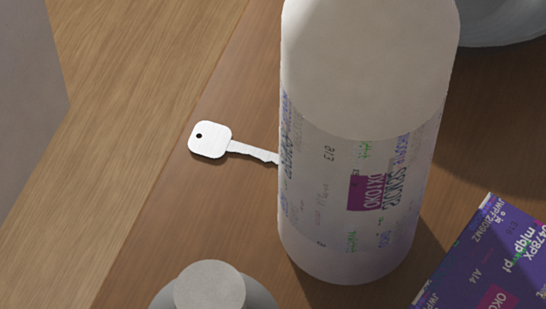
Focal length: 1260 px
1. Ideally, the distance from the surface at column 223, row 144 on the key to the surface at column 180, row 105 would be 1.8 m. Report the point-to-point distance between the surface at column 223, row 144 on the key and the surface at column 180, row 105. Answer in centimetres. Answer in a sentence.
In the real scene, the surface at column 223, row 144 on the key and the surface at column 180, row 105 are separated by 86.2 cm, point to point.
